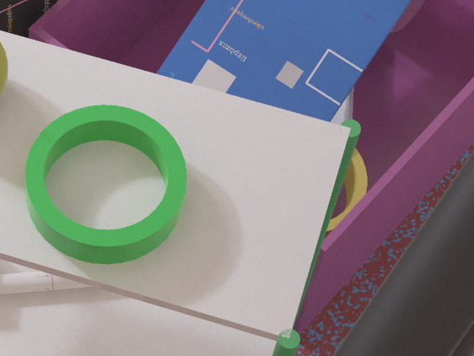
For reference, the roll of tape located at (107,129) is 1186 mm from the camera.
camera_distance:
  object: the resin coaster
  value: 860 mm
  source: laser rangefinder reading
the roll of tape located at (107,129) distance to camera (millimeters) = 1186
